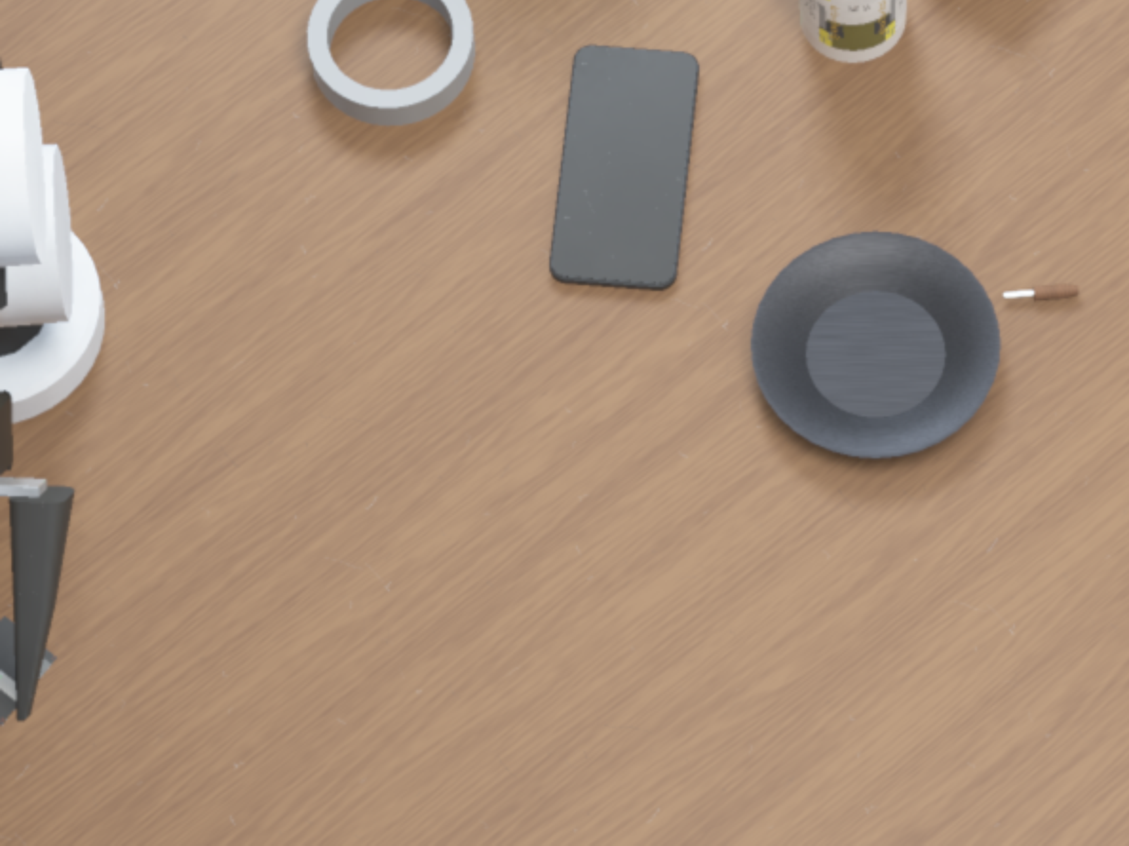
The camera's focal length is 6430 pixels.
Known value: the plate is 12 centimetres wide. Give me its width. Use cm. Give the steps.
Real size = 12.0 cm (as stated)
Answer: 12.0 cm
